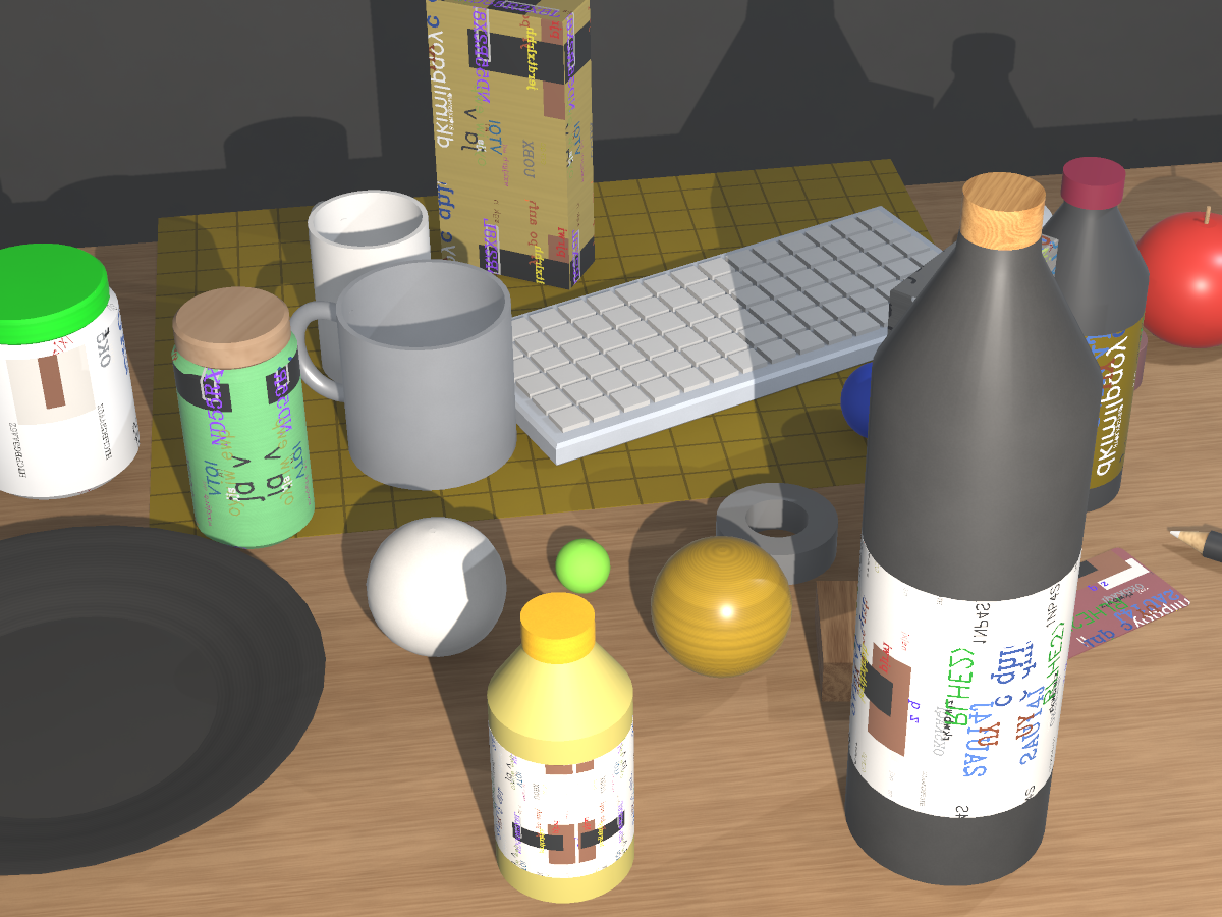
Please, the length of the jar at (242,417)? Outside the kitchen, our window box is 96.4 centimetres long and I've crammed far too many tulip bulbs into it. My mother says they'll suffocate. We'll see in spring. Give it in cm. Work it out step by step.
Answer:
Depth ≈ 116.7 cm
Endpoints: (227, 287), (255, 548)
Apparent size = √((255 - 227)² + (548 - 287)²) = 262 px
Focal length ≈ 2320 px
Actual size = depth × apparent size / focal length = 116.7 × 262 / 2320 = 13.2 cm
